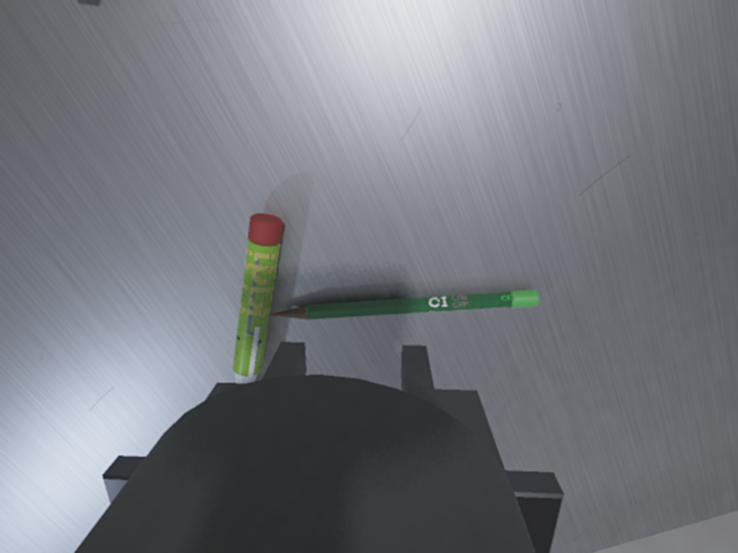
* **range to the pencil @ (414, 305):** 187 mm.
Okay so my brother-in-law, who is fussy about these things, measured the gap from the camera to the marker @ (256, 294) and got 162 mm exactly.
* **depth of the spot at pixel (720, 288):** 175 mm.
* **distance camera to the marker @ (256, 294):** 162 mm.
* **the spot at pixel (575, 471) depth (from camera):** 216 mm.
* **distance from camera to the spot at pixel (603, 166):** 155 mm.
